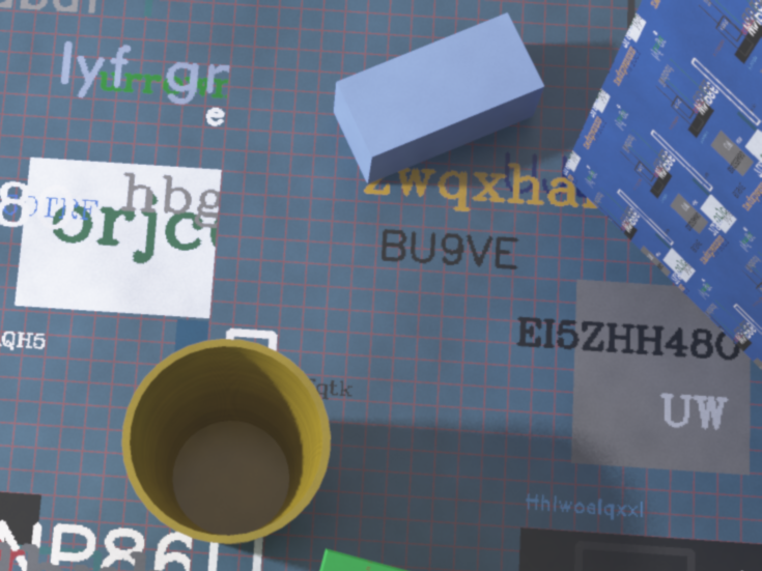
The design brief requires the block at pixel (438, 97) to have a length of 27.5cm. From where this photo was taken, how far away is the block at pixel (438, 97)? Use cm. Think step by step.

Real size ~ 8.6 cm
Edge pixels: (345, 135), (530, 60)
Apparent size = sqrt((530 - 345)**2 + (135 - 60)**2) = 200 px
Focal length ~ 1780 px
Distance = focal length * real size / apparent size = 1780 * 8.6 / 200 = 76.5 cm
